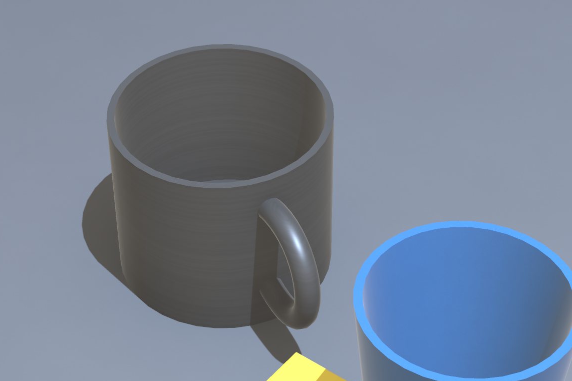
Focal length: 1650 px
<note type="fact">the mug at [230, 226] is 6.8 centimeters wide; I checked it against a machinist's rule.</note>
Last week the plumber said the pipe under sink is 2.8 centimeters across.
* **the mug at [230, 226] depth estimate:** 49.1 centimeters
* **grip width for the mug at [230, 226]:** 6.8 centimeters
